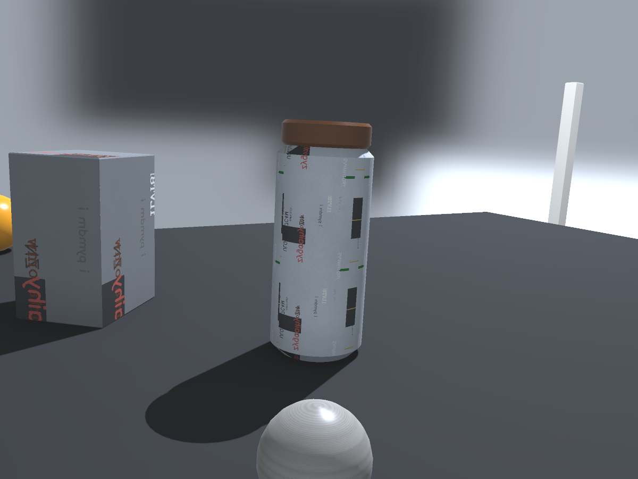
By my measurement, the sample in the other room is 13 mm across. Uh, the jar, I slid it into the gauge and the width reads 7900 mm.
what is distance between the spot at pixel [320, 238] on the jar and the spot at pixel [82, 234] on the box I get 167 mm.
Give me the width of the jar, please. Roughly 57 mm. The 7900 mm figure must have the wrong number or unit.
